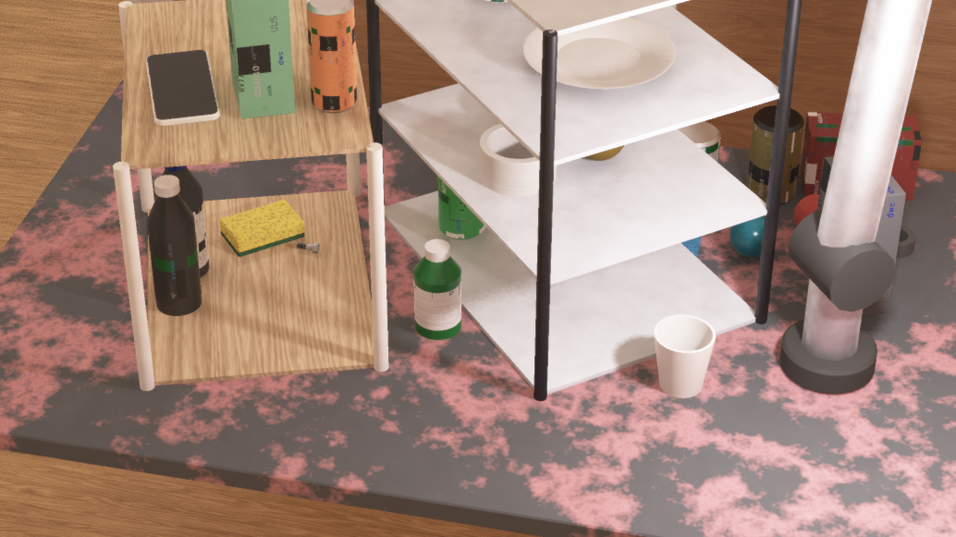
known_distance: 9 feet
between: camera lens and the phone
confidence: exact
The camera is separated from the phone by 9 feet.
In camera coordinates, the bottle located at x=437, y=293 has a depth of 9 feet.
